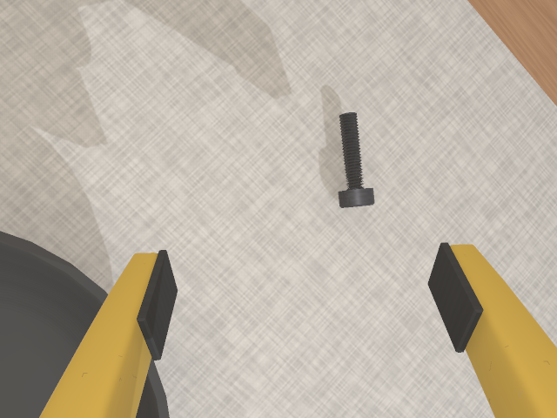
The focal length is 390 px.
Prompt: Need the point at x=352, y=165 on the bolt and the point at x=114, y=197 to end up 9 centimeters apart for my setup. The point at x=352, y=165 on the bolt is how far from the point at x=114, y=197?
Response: 10 centimeters.

